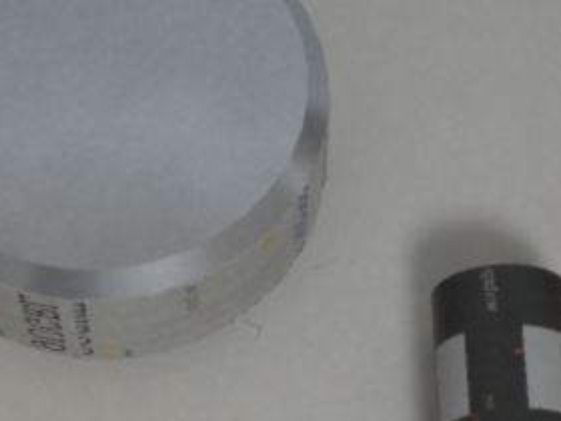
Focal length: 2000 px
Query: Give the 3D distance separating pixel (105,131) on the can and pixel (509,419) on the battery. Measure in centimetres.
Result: My estimate is 9 cm.
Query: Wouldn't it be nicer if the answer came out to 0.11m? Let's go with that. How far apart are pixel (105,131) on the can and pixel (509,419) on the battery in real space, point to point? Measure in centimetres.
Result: Roughly 9 cm.
